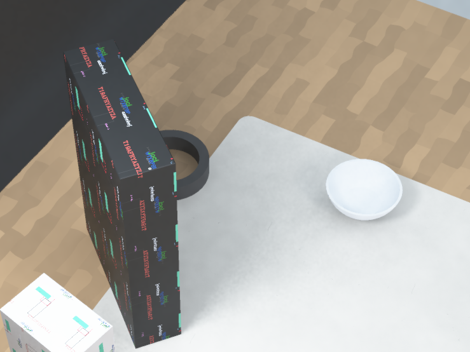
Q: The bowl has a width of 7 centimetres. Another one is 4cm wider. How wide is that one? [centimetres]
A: 11cm
